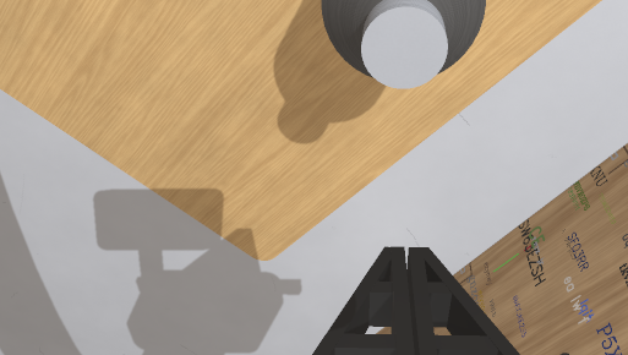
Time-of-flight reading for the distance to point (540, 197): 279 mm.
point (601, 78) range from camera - 237 mm
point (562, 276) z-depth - 545 mm
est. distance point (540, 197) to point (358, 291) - 234 mm
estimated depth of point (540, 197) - 279 mm
